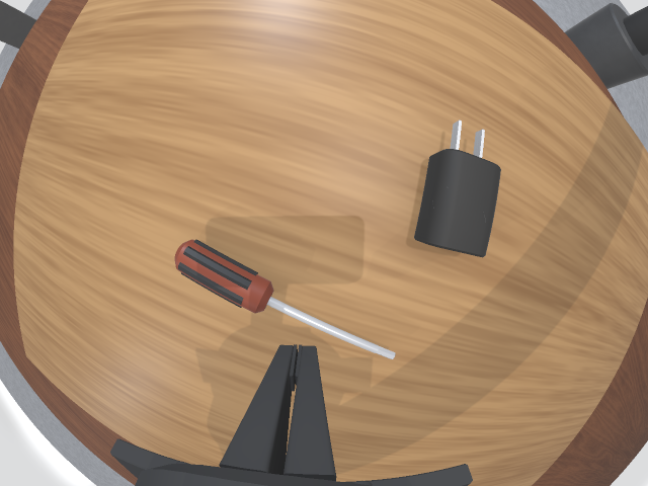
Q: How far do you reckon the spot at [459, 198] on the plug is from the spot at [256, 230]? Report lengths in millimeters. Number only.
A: 90
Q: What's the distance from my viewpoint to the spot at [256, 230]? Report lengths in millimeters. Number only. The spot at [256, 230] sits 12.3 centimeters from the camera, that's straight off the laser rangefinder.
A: 123
